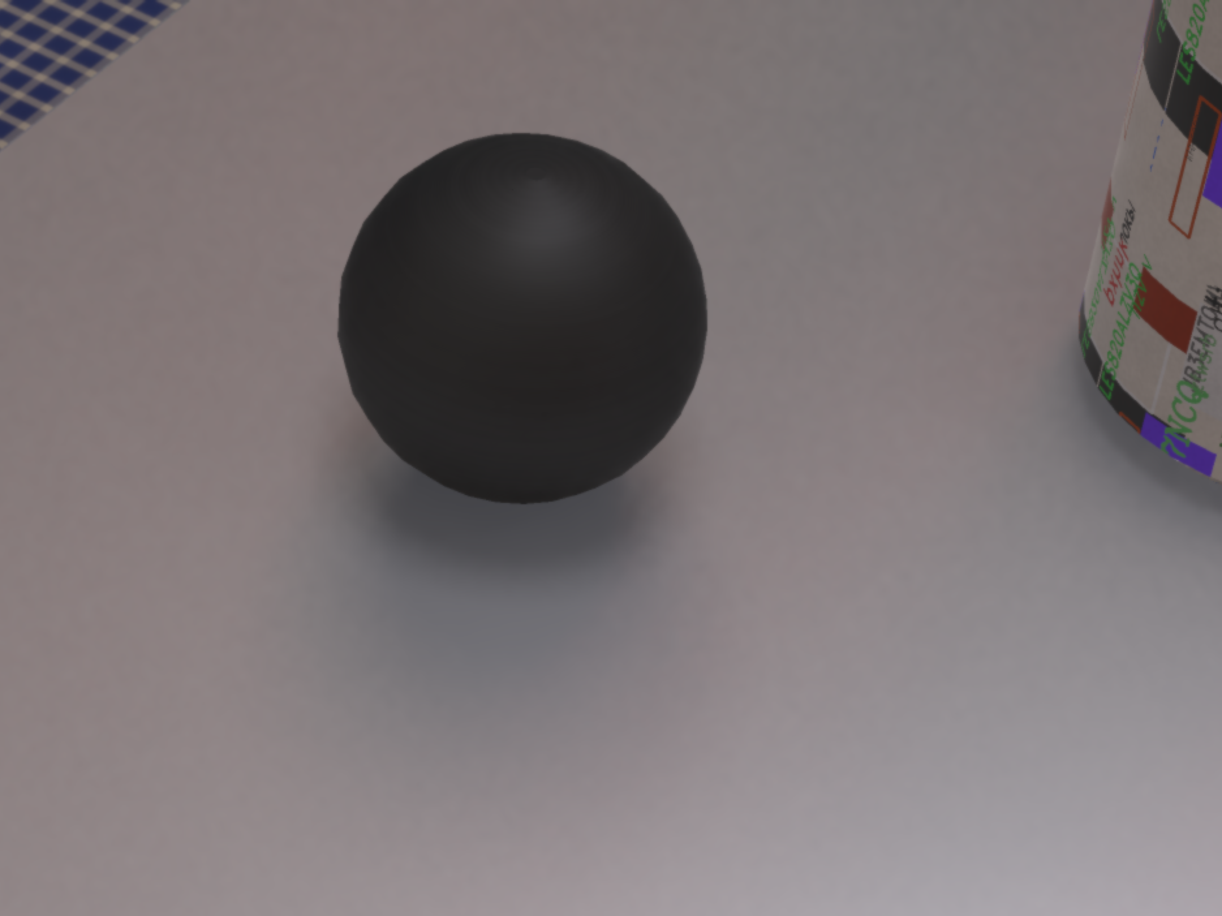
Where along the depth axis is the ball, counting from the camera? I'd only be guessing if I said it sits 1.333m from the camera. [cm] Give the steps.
Real size ~ 4.6 cm
Endpoints: (339, 318), (706, 318)
Size in pixels = 706 - 339 = 367 px
Focal length ~ 3640 px
Distance from the camera = focal length * real size / size in pixels = 3640 * 4.6 / 367 = 45.6 cm
